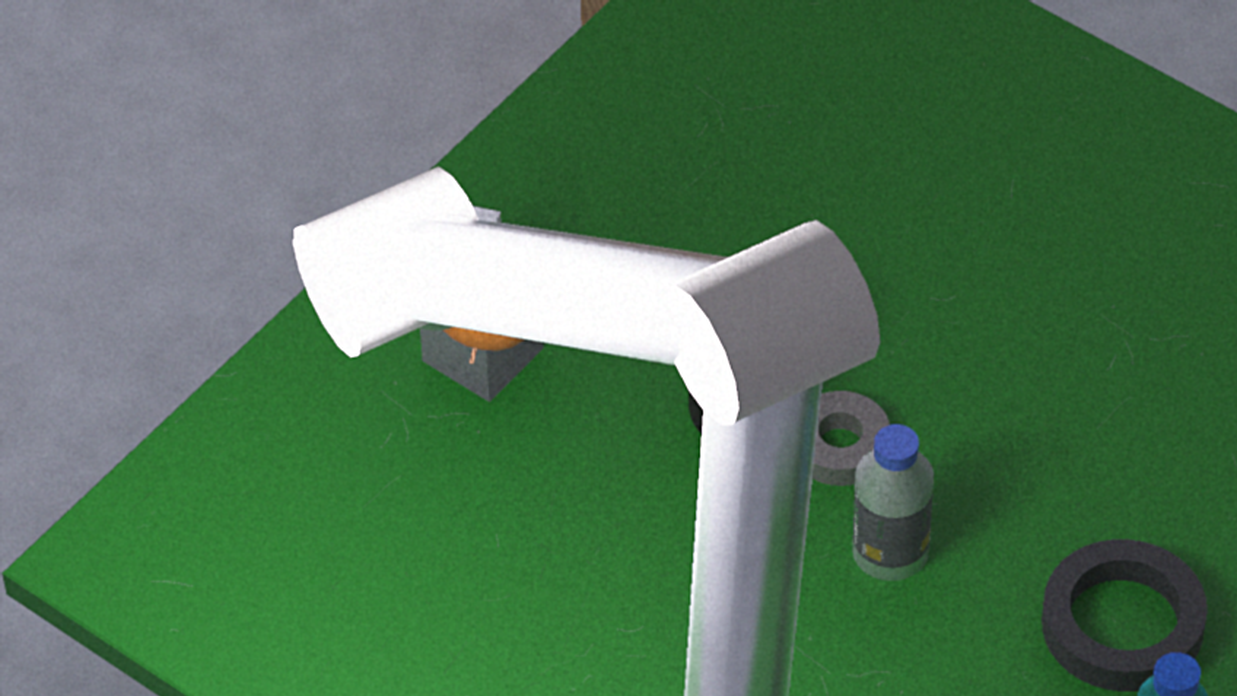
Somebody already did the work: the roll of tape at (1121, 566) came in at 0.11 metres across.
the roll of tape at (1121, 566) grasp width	0.11 metres
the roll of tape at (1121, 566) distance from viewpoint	3 metres
